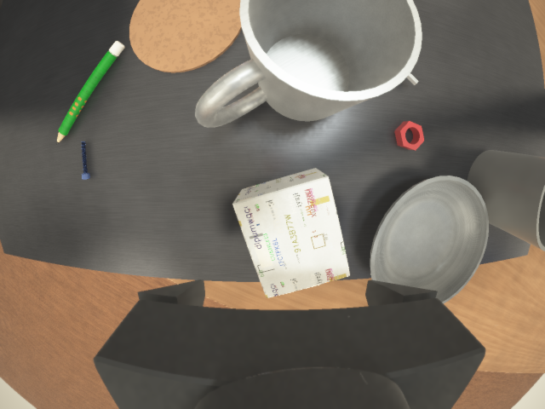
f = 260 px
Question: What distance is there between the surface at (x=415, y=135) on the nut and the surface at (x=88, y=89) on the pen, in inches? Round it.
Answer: Approximately 10 inches

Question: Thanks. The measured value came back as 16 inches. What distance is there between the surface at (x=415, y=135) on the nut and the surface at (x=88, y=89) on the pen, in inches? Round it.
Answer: 16 inches

